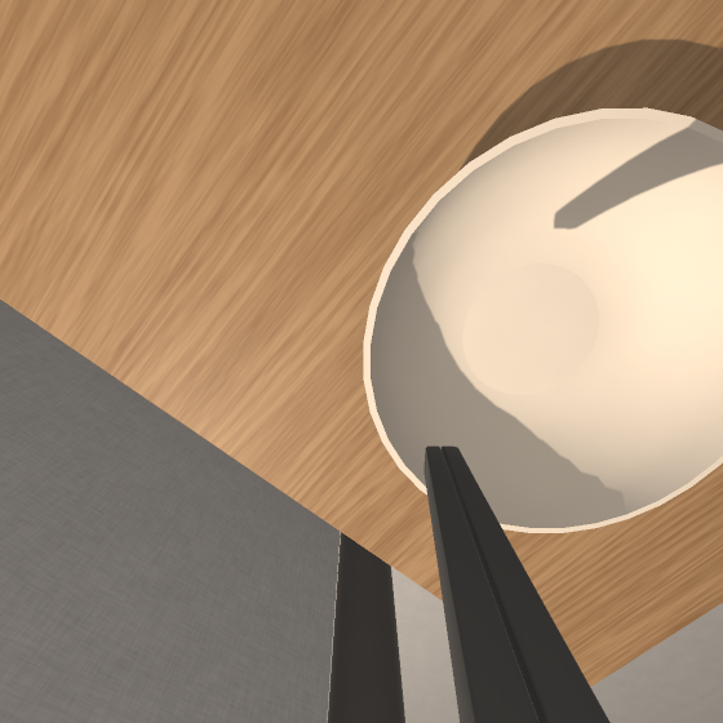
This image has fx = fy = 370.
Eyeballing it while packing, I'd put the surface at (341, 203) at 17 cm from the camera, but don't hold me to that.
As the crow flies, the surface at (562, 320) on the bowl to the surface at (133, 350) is 22.8 cm.
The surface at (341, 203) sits 17.6 cm from the camera.
